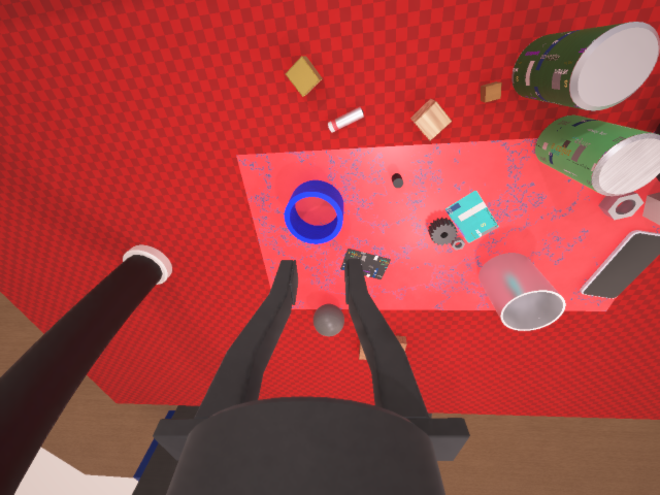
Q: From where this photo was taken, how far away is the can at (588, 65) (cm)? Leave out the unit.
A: 24
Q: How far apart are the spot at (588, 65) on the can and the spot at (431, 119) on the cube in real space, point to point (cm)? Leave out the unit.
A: 14.8
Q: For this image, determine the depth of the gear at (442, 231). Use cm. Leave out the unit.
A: 45.1
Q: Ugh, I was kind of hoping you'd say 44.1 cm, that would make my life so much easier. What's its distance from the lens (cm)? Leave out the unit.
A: 45.1
